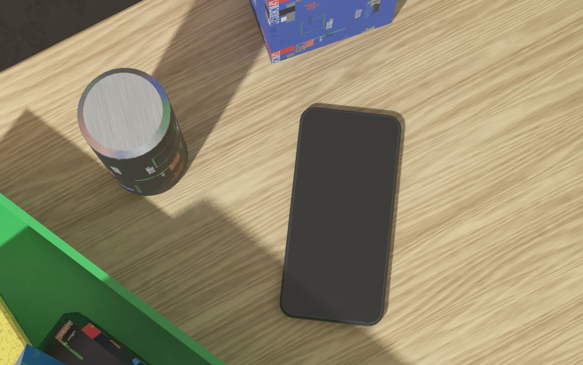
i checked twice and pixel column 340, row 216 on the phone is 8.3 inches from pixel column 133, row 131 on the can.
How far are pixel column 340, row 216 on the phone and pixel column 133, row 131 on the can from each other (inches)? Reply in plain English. I get 8.3 inches.
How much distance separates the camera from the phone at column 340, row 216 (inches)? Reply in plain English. 38.8 inches from the camera.
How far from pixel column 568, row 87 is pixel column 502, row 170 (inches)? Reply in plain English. I get 3.4 inches.
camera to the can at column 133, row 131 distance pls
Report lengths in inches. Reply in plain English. It's 33.2 inches away.
